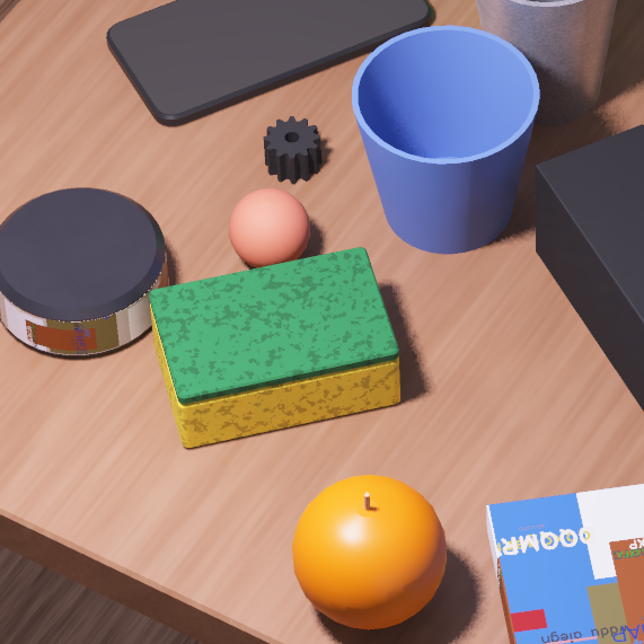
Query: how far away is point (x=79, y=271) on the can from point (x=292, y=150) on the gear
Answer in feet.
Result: About 0.4 ft
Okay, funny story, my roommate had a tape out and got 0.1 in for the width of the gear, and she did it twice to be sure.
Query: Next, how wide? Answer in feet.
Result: About 0.1 ft, going by the photo. Is 0.1 in a typo?
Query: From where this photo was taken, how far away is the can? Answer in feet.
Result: About 7.4 ft
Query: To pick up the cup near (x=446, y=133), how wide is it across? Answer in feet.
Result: About 0.3 ft
